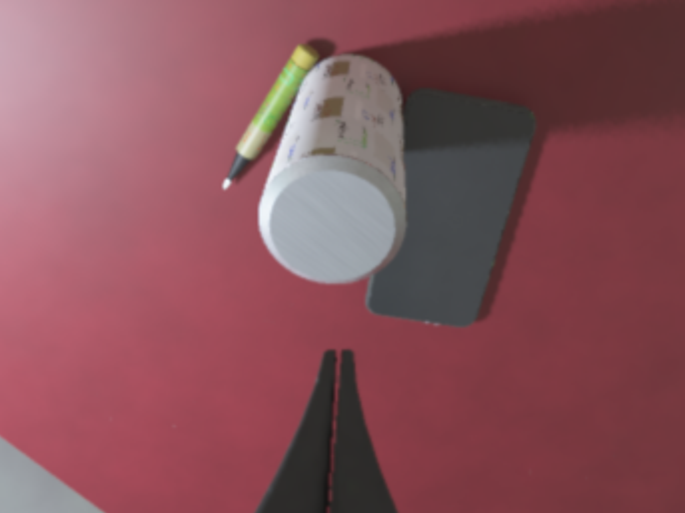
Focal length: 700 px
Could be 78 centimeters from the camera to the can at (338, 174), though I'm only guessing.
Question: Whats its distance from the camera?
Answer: 23.8 centimeters

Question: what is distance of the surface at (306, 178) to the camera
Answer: 24 centimeters

